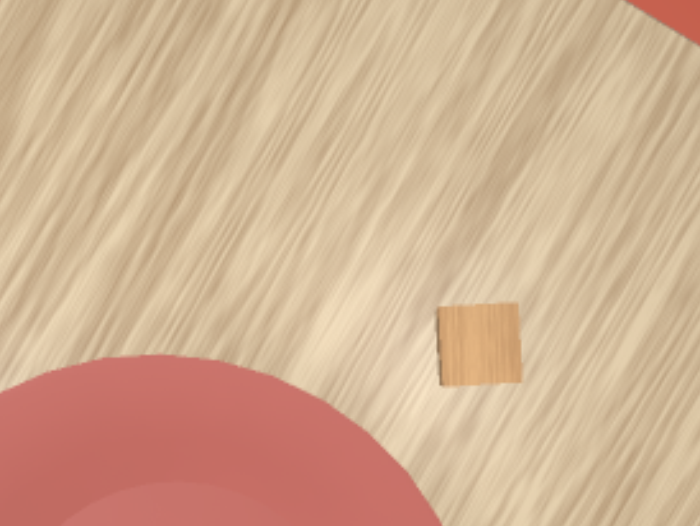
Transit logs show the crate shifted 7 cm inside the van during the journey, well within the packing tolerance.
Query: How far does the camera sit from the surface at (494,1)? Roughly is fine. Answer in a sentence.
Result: It's roughly 29 cm from the lens.
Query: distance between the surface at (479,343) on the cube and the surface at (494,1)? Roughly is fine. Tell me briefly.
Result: Approximately 15 cm.
